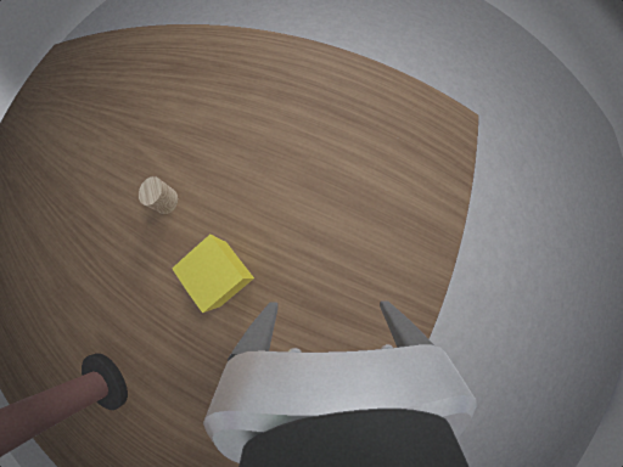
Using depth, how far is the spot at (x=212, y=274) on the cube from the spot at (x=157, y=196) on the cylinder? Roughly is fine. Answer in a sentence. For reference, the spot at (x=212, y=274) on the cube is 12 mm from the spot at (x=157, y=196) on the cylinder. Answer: Roughly 12 cm. The 12 mm figure must have the wrong number or unit.
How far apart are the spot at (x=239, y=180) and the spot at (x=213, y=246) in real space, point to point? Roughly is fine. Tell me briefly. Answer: About 10 cm.
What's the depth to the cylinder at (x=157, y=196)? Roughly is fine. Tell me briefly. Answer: About 24 cm from the camera.
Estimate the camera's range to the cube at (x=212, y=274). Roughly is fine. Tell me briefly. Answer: About 21 cm from the camera.
